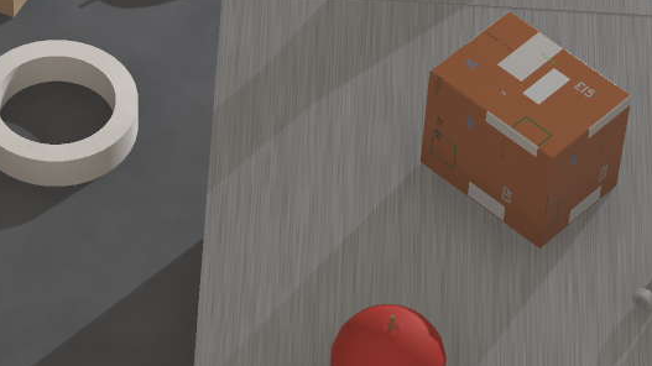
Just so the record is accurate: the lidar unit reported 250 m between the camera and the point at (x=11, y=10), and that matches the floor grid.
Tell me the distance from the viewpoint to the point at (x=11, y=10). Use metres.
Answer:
Roughly 2.23 m. The 250 m figure must have the wrong number or unit.
